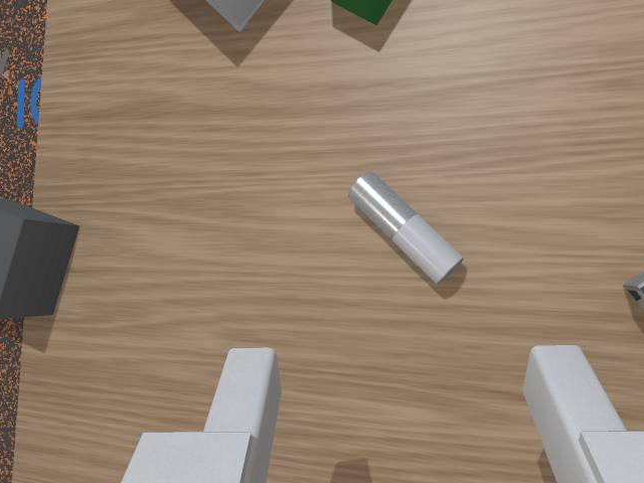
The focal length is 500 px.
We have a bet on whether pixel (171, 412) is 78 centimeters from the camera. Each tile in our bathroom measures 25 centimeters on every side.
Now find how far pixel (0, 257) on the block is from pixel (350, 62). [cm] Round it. about 18 centimeters
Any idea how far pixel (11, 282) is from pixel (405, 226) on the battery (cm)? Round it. about 18 centimeters
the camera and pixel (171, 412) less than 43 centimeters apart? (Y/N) Y
